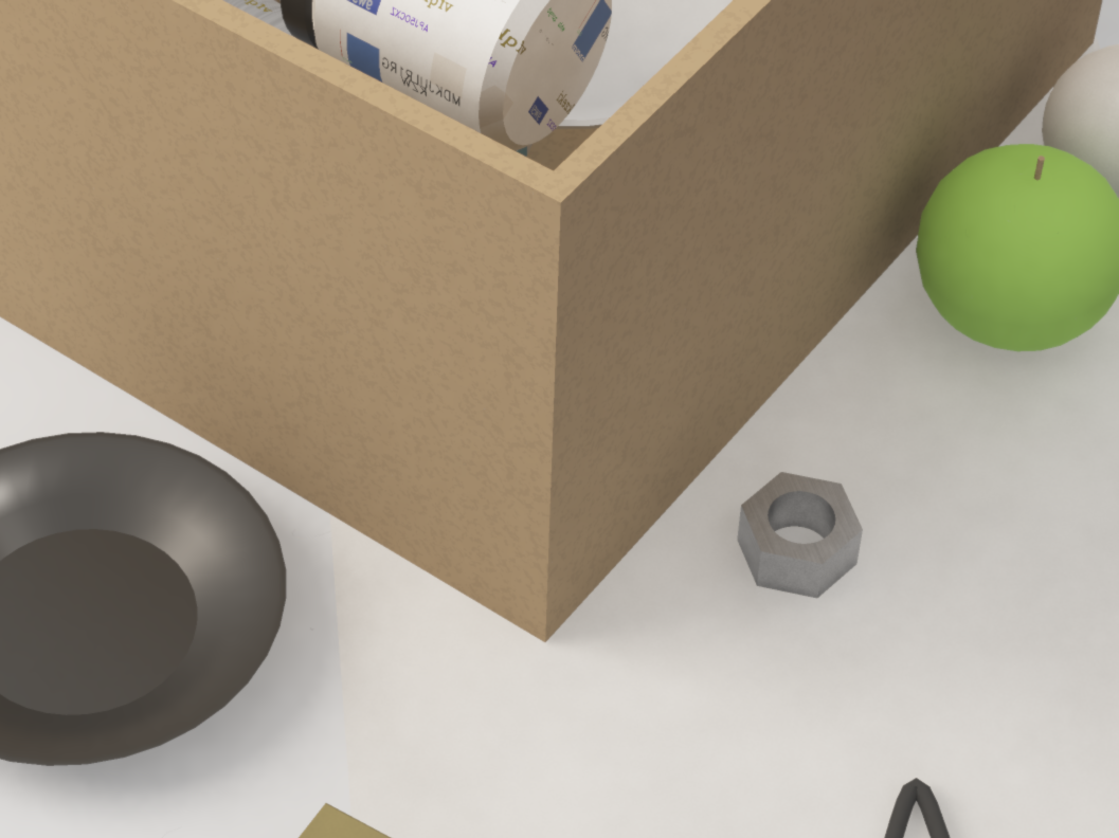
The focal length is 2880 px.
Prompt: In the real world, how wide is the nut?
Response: 1.7in

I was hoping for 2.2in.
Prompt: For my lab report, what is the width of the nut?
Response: 1.7in

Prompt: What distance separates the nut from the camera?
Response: 41.5in

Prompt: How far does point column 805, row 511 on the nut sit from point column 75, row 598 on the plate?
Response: 10.5in

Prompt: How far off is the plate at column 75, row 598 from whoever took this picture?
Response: 40.9in

